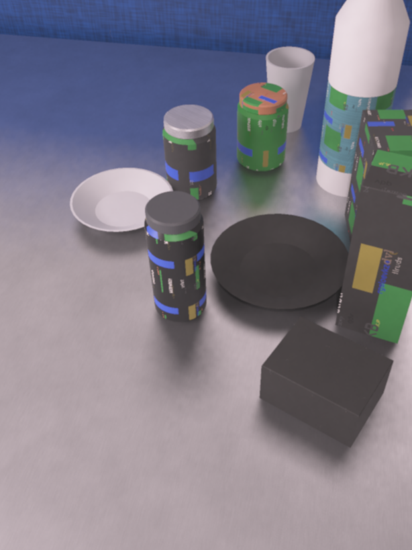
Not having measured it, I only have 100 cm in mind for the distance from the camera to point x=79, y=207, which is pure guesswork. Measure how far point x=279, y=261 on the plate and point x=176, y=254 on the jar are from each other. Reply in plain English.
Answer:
A straight line from point x=279, y=261 on the plate to point x=176, y=254 on the jar would be 19.1 cm long.
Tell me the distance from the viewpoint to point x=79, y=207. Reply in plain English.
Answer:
The depth of point x=79, y=207 is 86.4 cm.
